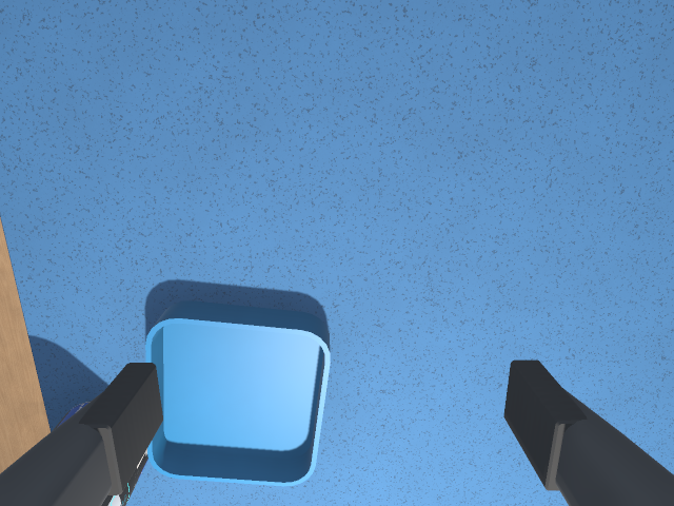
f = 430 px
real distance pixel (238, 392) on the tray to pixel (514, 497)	26.7 cm
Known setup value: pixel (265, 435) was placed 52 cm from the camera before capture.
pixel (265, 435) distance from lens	52 cm
